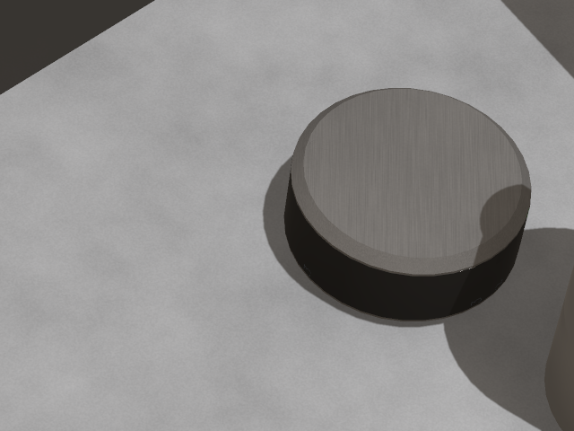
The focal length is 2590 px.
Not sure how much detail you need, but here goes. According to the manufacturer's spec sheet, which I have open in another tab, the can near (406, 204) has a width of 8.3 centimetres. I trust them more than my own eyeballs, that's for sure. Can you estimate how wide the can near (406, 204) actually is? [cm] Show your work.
True span: about 8.3 cm, as given
No estimate is needed, so the answer is 8.3 cm.
